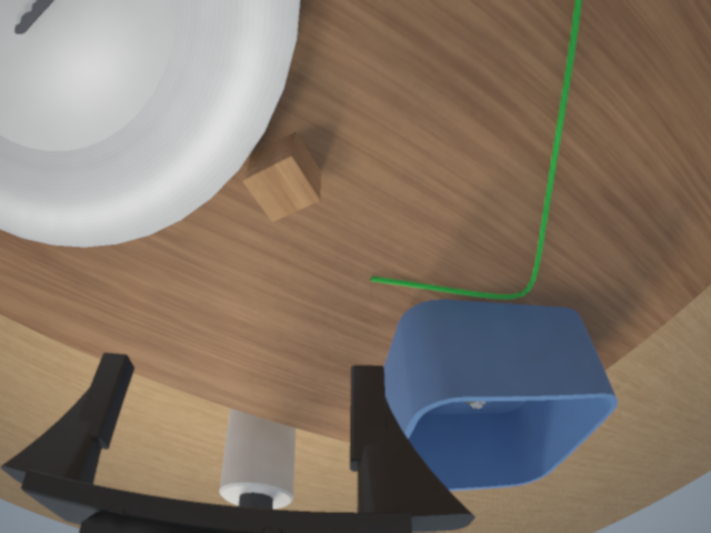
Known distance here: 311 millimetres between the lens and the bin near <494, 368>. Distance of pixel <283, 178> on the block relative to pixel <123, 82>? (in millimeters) It comes to 111 mm.
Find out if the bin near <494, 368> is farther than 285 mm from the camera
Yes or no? yes
